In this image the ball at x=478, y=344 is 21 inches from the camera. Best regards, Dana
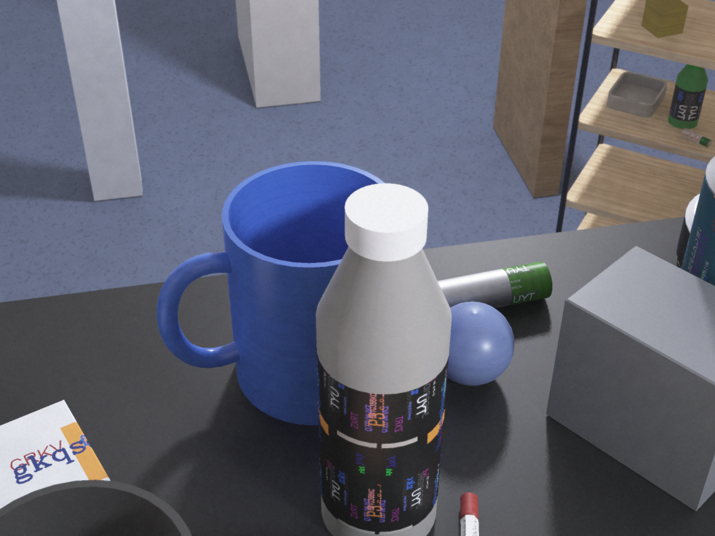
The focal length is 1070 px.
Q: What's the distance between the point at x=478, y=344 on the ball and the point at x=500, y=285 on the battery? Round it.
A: 3 inches
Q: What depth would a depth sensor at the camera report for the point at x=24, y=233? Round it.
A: 86 inches
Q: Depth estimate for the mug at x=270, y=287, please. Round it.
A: 19 inches
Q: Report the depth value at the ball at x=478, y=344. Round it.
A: 21 inches
